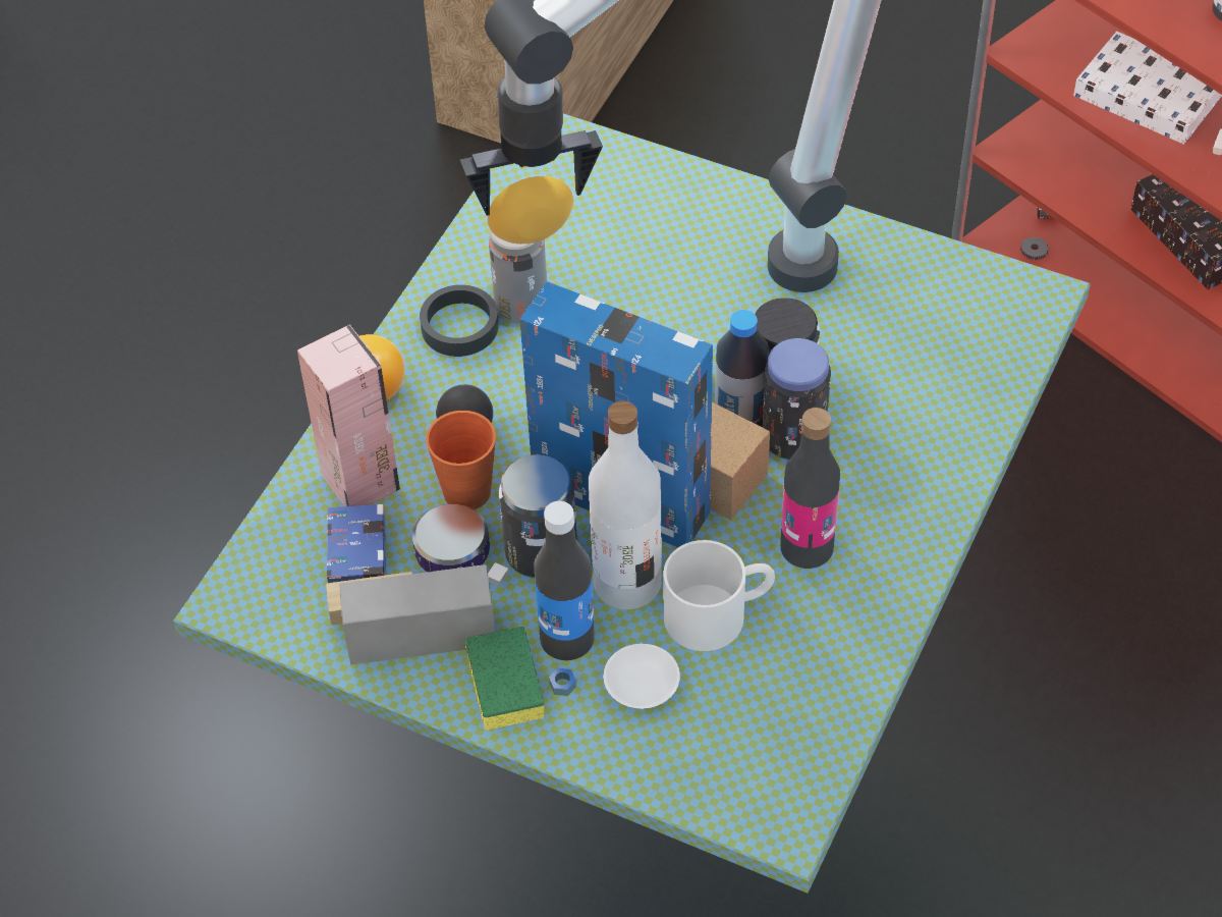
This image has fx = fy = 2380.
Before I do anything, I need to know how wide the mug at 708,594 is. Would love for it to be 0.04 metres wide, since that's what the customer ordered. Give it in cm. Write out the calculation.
Distance ≈ 258.4 cm
Opposite edges: (664, 576), (744, 614)
Size in pixels = √((744 - 664)² + (614 - 576)²) = 89 px
Real size = distance · size in pixels / focal length = 258.4 · 89 / 2380 = 9.7 cm
